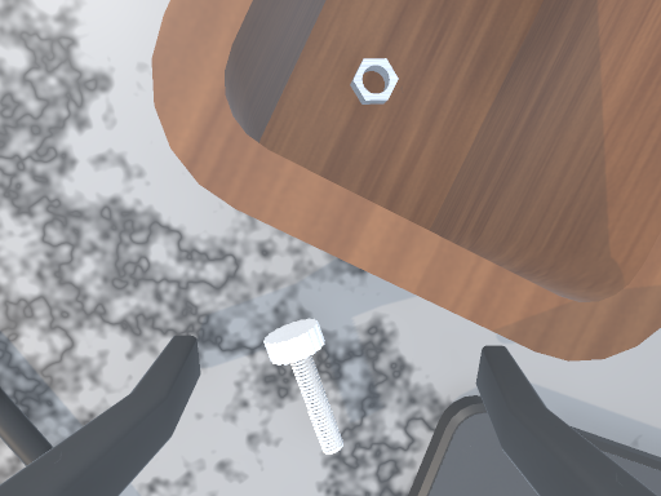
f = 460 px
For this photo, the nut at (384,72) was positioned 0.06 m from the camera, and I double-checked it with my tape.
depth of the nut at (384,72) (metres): 0.06
